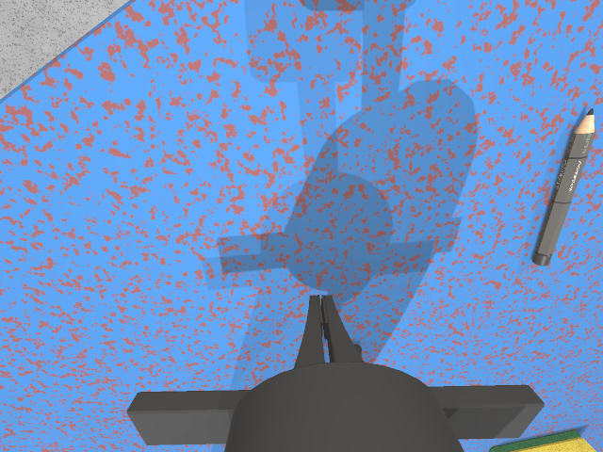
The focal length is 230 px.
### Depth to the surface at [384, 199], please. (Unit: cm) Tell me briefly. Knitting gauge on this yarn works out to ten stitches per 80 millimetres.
11.5 centimeters, roughly.

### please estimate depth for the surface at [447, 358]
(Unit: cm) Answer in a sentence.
That's 17.6 centimeters.

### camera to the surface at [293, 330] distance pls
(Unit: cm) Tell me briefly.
Close to 14.7 centimeters.

